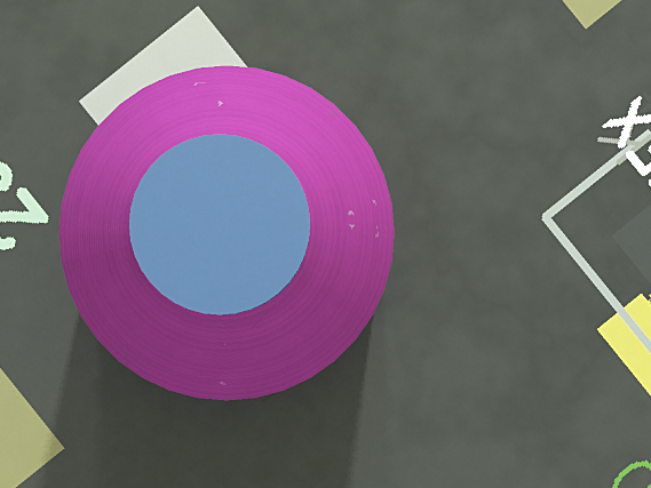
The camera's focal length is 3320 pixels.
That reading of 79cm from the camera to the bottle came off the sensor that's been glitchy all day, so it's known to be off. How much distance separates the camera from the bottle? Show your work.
Actual span ≈ 6.0 cm
Edge pixels: (108, 350), (344, 115)
Apparent span = √((344 - 108)² + (350 - 115)²) = 333 px
Depth = focal length · actual span / apparent span = 3320 · 6.0 / 333 = 59.8 cm
